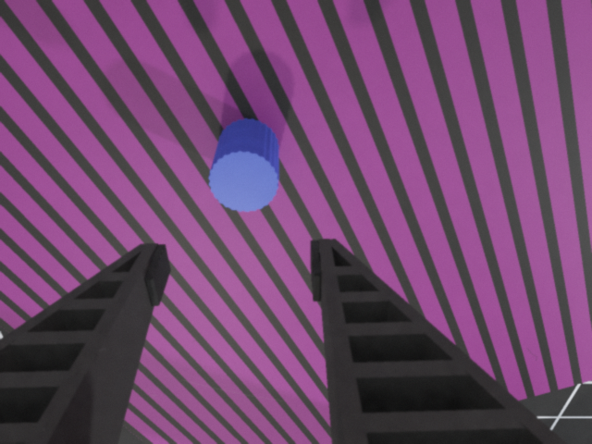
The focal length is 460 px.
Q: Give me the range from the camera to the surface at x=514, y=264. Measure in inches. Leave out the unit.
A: 7.9
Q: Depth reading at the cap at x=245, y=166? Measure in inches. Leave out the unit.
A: 5.6
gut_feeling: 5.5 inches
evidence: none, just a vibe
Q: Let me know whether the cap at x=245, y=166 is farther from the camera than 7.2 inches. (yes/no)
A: No.
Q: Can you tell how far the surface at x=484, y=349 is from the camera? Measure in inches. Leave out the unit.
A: 9.2
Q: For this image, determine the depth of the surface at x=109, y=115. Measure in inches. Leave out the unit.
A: 6.2
